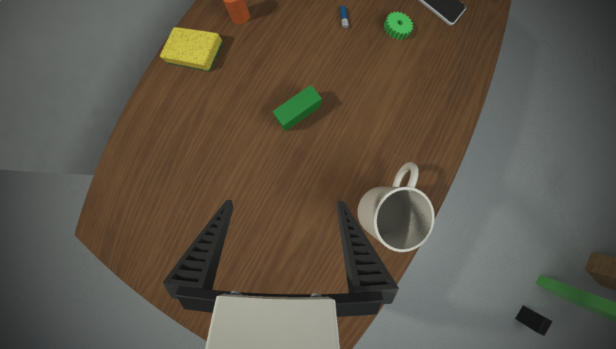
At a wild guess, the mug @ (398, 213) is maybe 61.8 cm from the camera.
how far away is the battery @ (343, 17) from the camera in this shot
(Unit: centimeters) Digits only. 40.2
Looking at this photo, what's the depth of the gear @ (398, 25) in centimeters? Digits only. 39.1
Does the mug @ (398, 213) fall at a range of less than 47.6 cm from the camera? yes
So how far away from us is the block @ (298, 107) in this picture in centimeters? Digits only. 36.6
